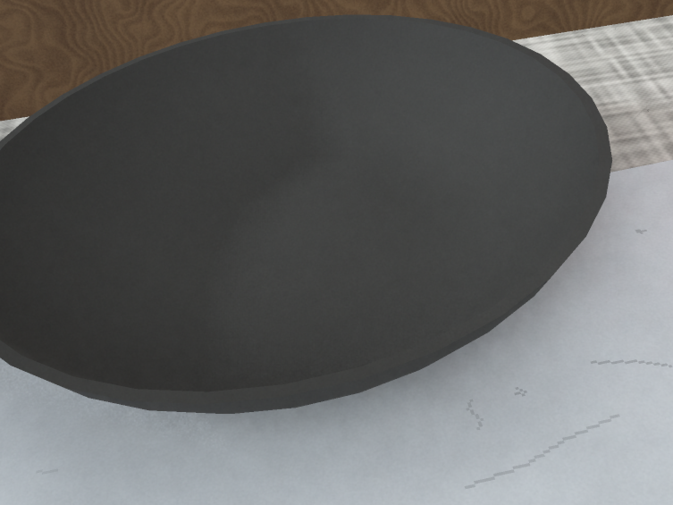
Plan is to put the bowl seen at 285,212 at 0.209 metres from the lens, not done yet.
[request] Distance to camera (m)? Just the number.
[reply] 0.25
